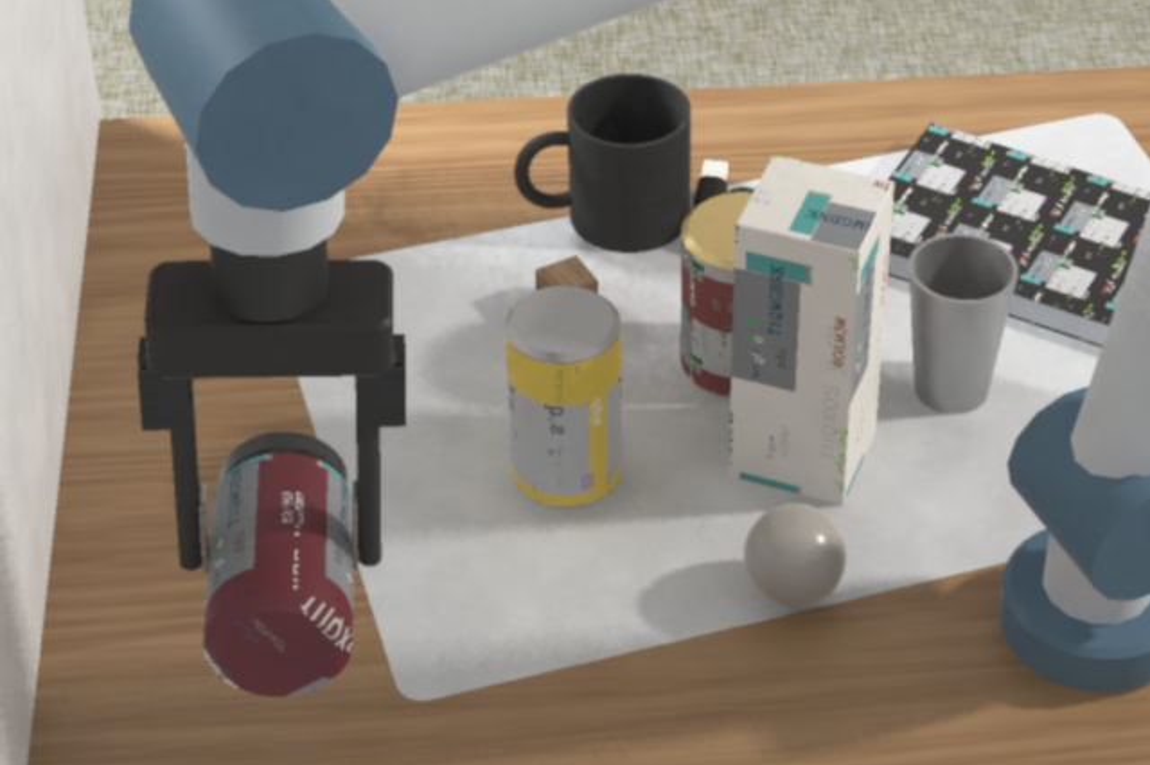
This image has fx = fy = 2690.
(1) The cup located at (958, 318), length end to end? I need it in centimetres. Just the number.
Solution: 11
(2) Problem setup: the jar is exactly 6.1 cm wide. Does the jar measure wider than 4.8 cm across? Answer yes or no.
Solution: Yes
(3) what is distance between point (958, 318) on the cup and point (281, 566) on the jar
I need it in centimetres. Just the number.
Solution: 55.7
